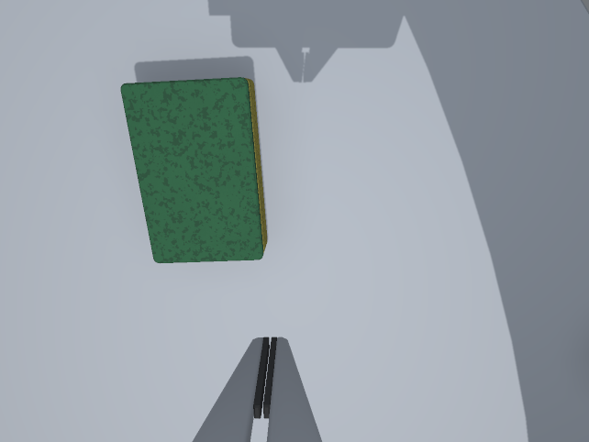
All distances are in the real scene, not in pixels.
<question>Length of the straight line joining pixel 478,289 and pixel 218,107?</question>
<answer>22.5cm</answer>
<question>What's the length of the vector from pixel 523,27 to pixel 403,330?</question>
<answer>22cm</answer>
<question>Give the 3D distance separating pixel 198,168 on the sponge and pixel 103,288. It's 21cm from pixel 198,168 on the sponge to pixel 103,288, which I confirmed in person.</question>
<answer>21cm</answer>
